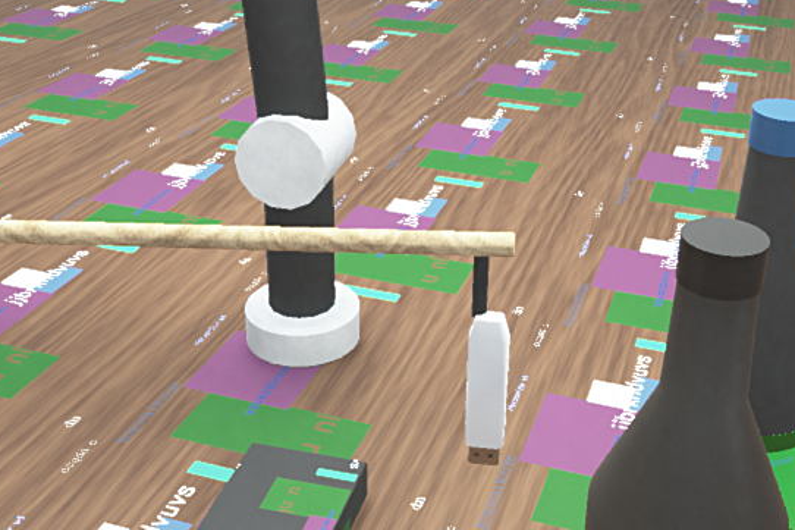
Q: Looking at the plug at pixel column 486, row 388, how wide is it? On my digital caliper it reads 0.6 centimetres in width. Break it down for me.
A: True size ≈ 0.6 cm, as given
There's nothing to calculate: the width is 0.6 cm.
